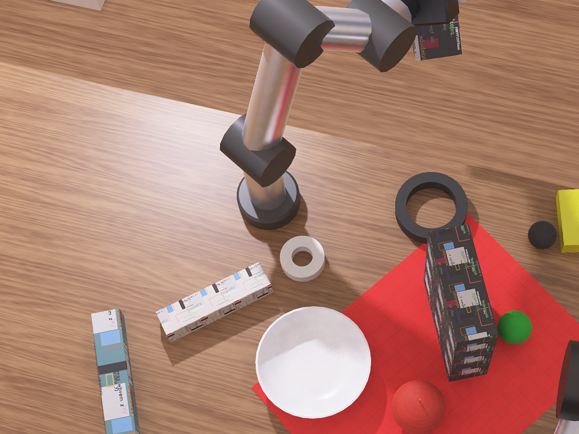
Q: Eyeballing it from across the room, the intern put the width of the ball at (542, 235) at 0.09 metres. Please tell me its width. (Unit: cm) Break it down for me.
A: Distance ≈ 179.8 cm
Edge pixels: (528, 235), (557, 235)
Apparent size = 557 − 528 = 29 px
Focal length ≈ 1220 px
Actual size = distance × apparent size / focal length = 179.8 × 29 / 1220 = 4.3 cm
